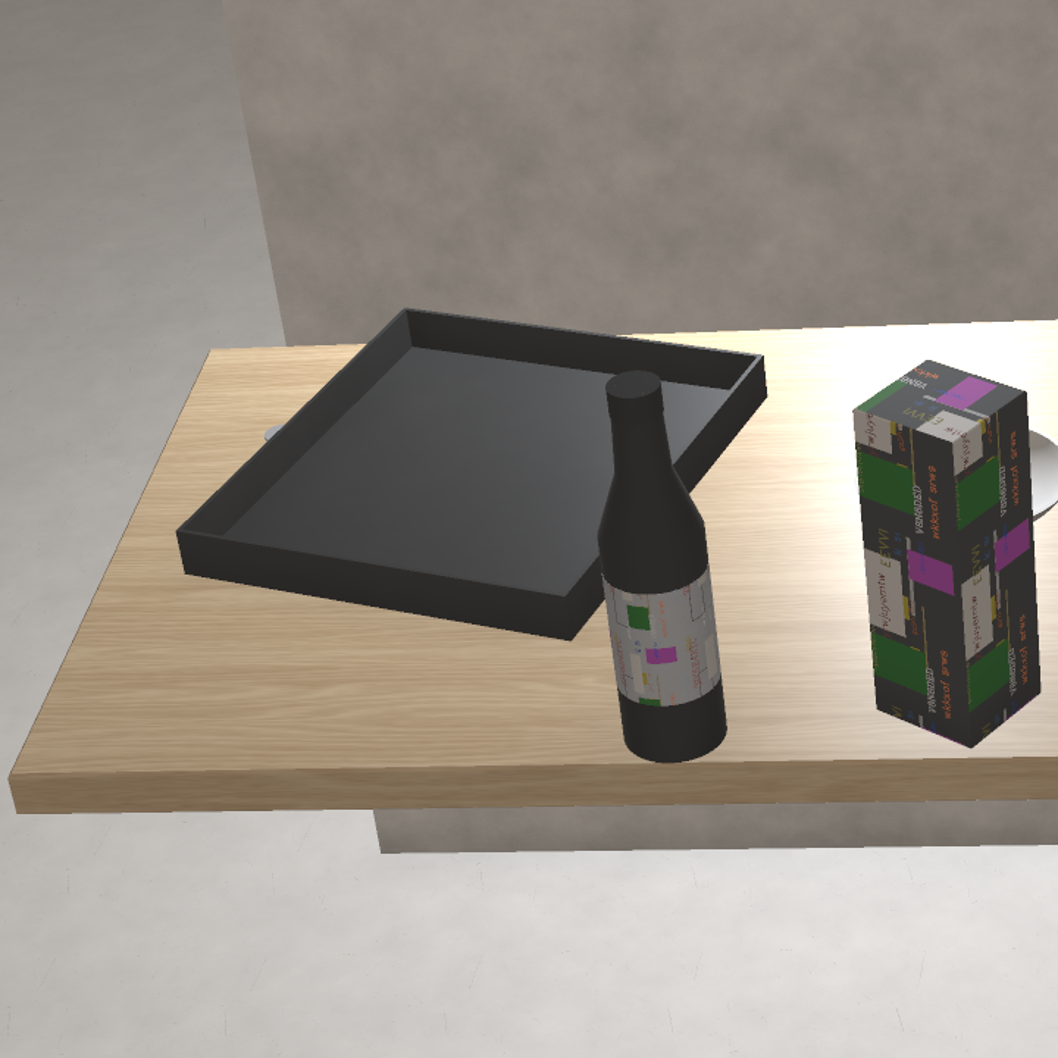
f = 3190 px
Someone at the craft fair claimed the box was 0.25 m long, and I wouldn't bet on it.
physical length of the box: 0.22 m
